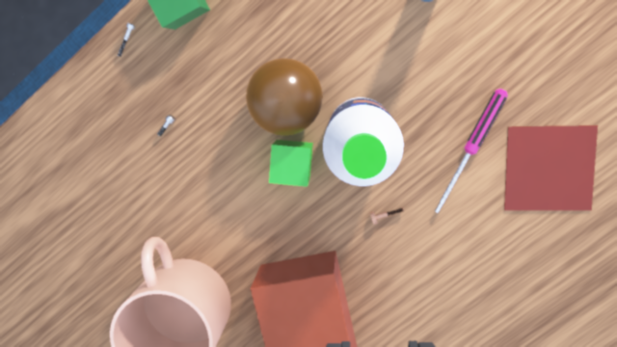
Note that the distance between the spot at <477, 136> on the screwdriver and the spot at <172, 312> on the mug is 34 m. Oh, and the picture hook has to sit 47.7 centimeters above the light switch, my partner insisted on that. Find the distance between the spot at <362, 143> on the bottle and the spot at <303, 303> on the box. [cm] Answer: Close to 18.7 centimeters.
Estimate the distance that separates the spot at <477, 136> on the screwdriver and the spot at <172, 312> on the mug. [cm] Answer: 34 m can't be right. It looks like about 34.4 centimeters.
